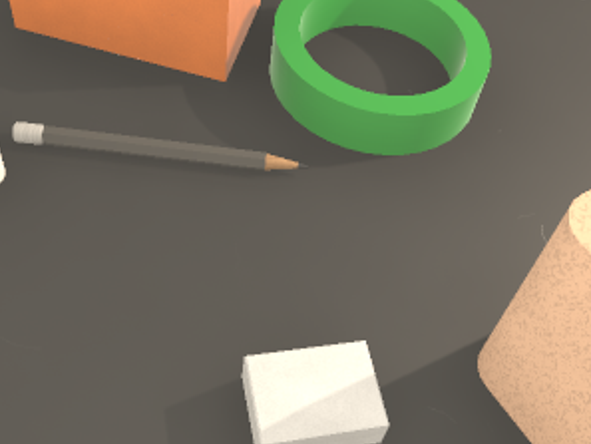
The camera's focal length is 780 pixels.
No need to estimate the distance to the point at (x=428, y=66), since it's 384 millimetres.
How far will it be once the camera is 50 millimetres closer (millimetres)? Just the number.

334

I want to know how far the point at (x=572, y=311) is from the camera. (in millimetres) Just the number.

224

